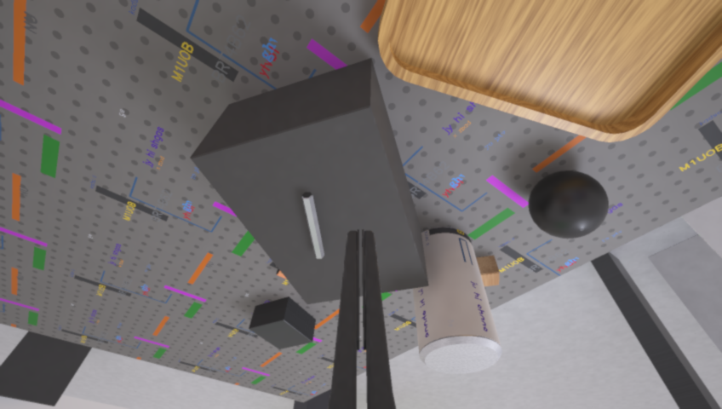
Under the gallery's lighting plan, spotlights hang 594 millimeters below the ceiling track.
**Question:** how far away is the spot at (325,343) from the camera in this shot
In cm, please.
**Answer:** 52.7 centimeters

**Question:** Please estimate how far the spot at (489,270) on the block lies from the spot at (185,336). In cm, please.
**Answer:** 47.4 centimeters

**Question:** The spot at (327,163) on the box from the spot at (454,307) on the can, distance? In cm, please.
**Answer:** 16 centimeters

